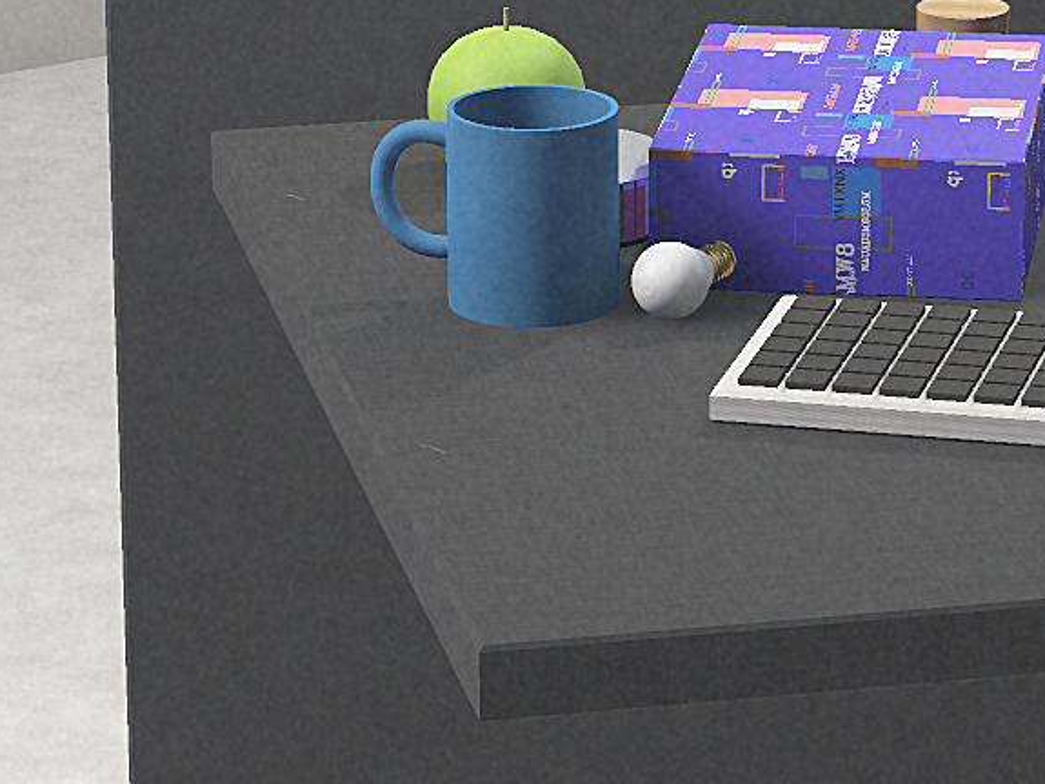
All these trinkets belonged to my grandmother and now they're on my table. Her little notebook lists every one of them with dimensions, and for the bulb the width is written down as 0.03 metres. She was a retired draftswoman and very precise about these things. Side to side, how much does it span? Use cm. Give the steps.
Physical span ~ 3.0 cm, as given
So the width is 3.0 cm.
